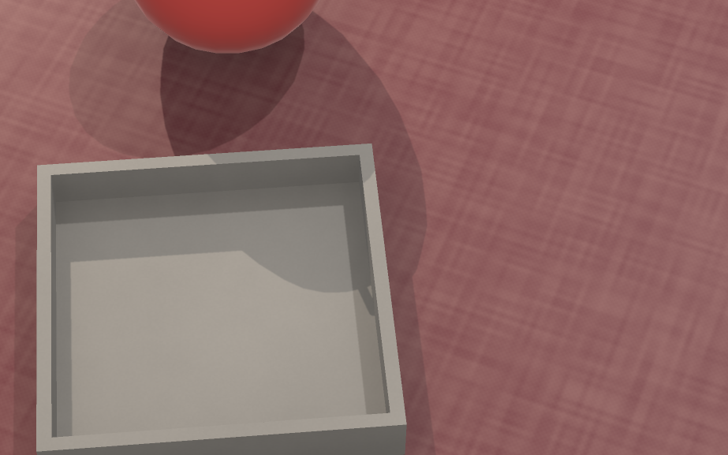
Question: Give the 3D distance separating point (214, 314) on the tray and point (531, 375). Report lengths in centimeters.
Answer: Straight line: 10 cm.

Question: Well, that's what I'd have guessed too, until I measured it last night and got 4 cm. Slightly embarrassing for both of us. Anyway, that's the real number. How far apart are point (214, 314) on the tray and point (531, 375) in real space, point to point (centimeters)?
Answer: The stated value is 4 cm.

